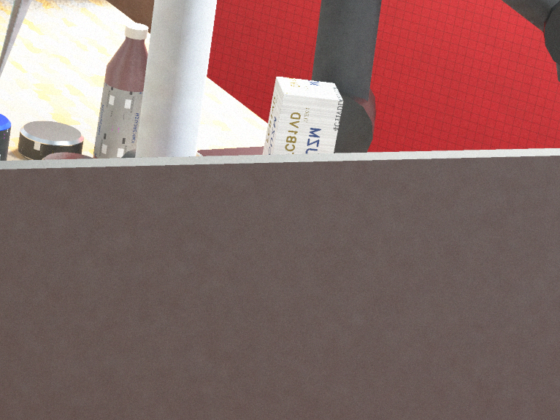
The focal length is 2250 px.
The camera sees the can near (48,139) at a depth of 2.94 m.
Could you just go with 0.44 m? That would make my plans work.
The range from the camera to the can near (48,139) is 2.94 m.
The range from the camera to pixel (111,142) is 2.95 m.
